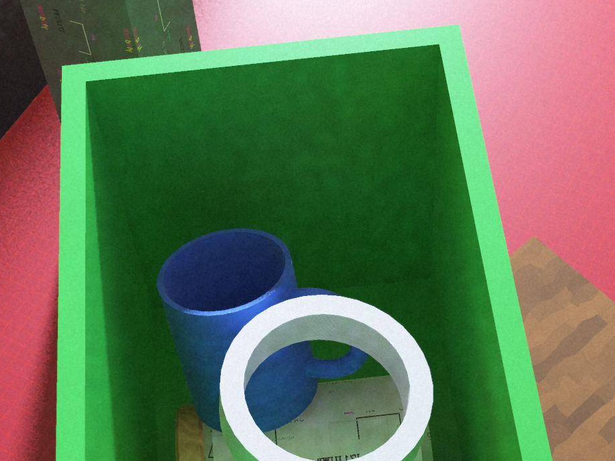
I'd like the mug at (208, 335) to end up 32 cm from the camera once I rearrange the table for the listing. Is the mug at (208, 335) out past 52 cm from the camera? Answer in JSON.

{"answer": true}

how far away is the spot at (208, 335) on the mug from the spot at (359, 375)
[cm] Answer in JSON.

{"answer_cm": 18}

